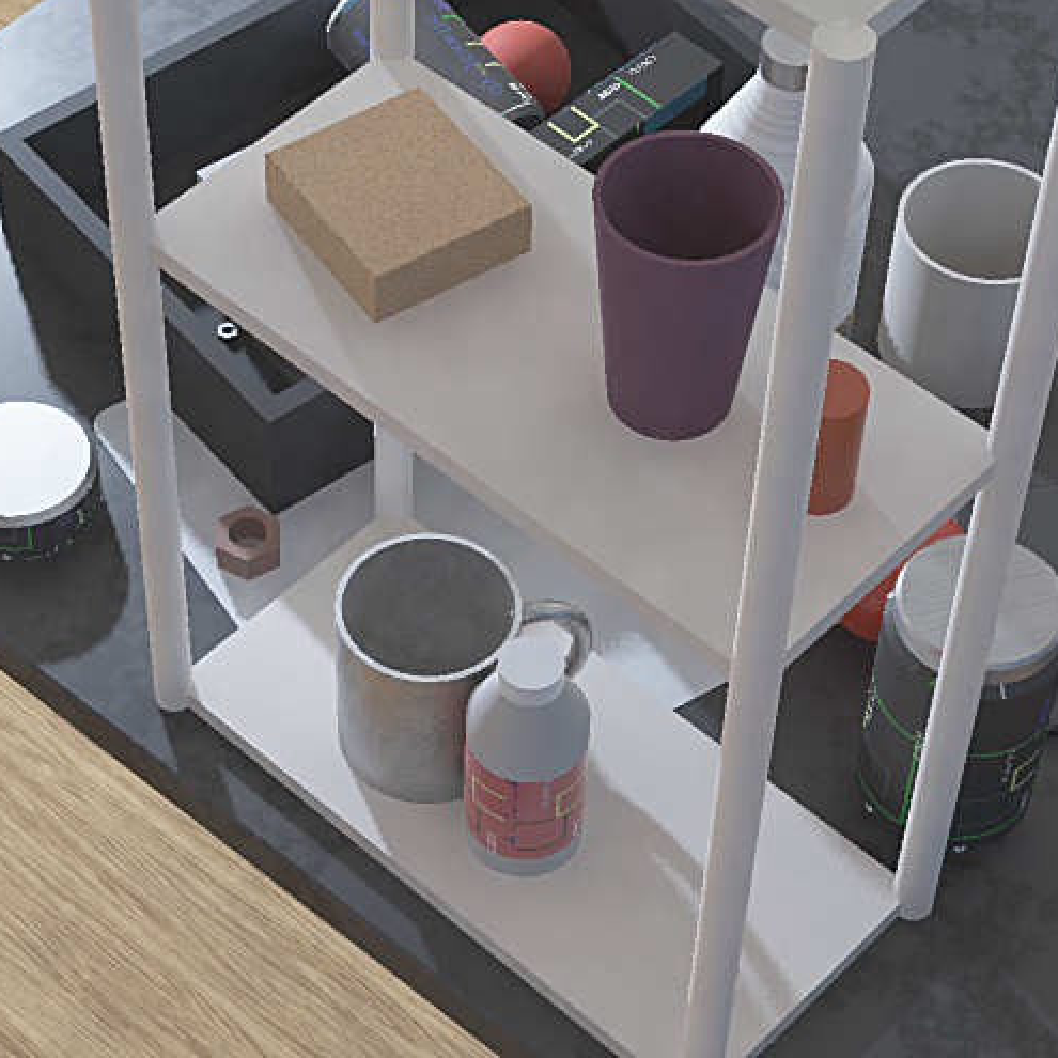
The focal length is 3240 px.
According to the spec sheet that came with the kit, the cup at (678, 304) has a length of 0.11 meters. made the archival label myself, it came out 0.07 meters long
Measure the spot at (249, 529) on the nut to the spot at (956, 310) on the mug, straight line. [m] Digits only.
0.34
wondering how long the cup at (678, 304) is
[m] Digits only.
0.11
